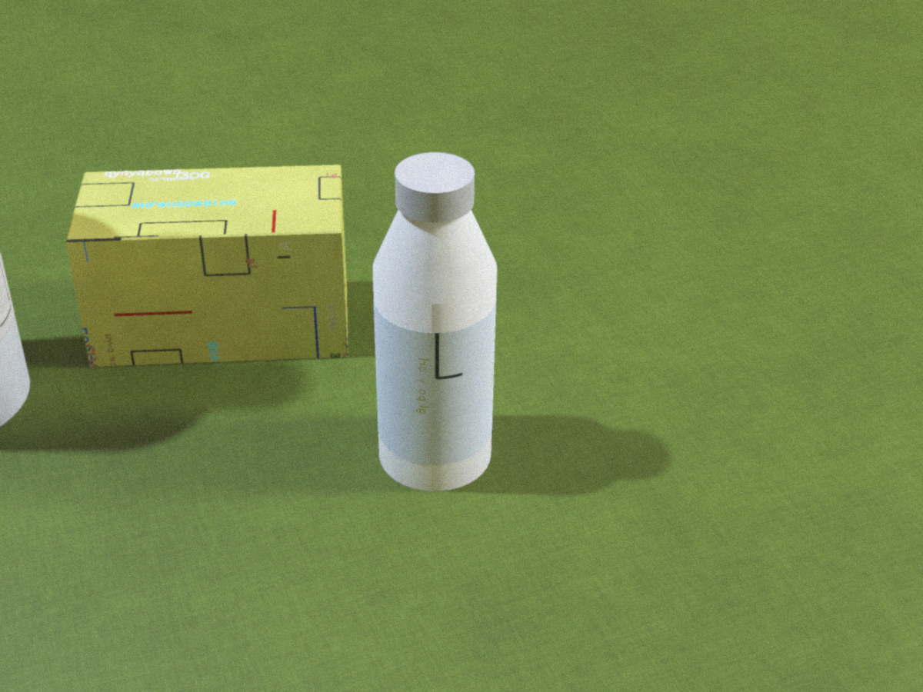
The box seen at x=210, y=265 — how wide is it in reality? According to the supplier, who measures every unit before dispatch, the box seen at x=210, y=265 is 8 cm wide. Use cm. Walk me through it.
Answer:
True size = 8.0 cm (as stated)
So the width is 8.0 cm.
